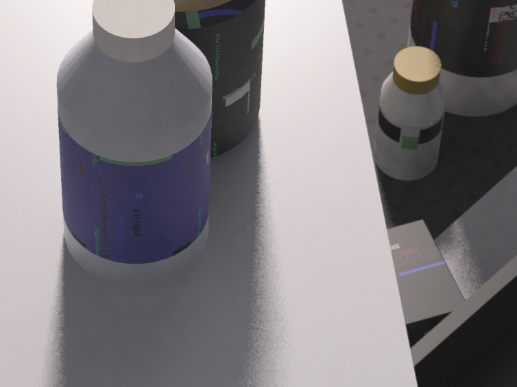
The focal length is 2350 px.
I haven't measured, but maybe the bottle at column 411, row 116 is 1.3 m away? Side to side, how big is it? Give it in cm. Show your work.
Distance from the camera ~ 152.1 cm
Endpoints: (379, 109), (443, 117)
Span in the image = sqrt((443 - 379)**2 + (117 - 109)**2) = 64 px
Real span = distance from the camera * span in the image / focal length = 152.1 * 64 / 2350 = 4.1 cm
